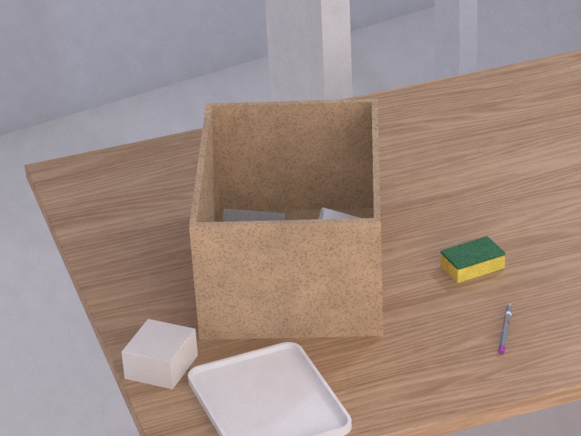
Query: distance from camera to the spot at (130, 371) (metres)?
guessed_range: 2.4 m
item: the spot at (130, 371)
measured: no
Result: 2.88 m
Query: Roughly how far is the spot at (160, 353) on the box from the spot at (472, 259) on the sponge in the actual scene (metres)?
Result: 0.58 m
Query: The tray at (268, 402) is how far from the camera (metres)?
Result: 2.82 m
